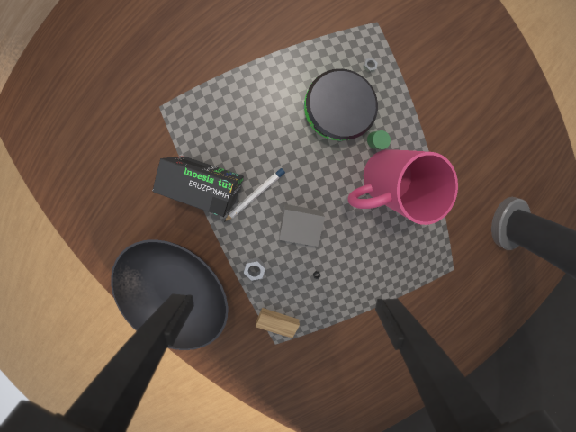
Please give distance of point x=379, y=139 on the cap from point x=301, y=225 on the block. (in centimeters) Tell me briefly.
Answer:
About 14 cm, straight-line.
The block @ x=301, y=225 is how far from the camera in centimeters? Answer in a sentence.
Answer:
It's 32 cm away.
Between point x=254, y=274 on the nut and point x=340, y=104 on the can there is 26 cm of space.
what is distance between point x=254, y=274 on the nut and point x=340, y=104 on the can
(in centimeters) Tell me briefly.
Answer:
From what you told me, 26 cm.
